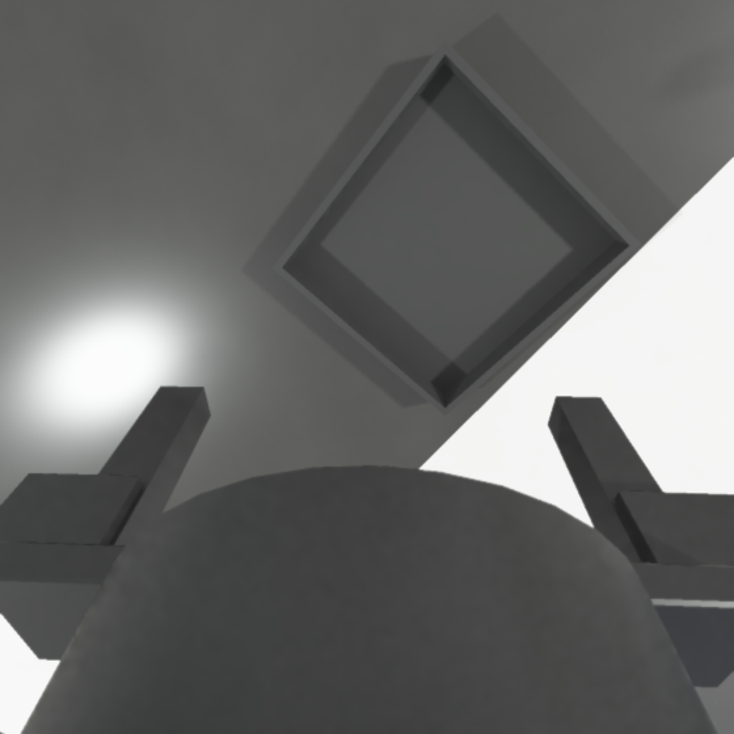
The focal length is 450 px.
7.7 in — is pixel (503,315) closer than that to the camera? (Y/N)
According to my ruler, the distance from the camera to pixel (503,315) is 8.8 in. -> N
